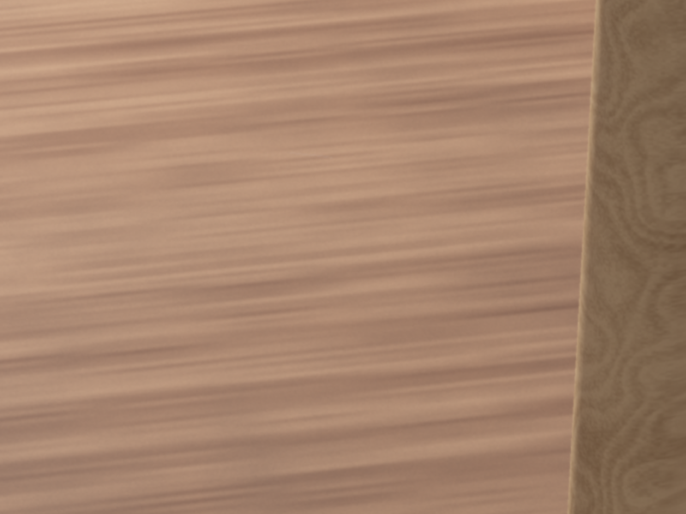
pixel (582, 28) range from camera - 132.1 cm
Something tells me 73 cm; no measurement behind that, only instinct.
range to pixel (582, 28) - 132.1 cm
